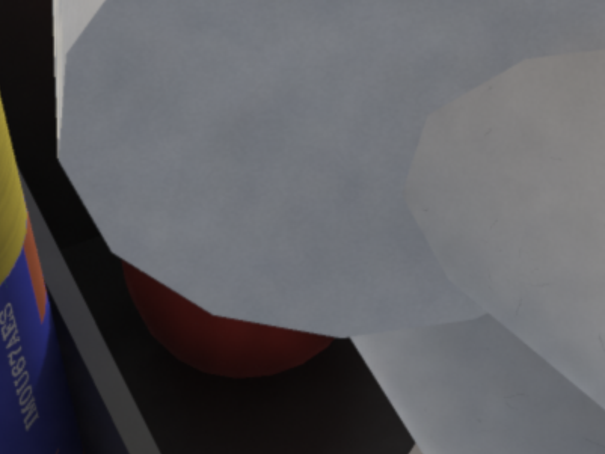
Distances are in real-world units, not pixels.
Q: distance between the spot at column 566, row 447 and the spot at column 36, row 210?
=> 44.2 cm
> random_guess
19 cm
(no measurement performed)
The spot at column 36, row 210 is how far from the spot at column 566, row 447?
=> 44.2 cm
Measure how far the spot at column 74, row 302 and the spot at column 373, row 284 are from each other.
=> 45.7 cm
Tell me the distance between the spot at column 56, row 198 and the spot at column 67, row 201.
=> 0.4 cm
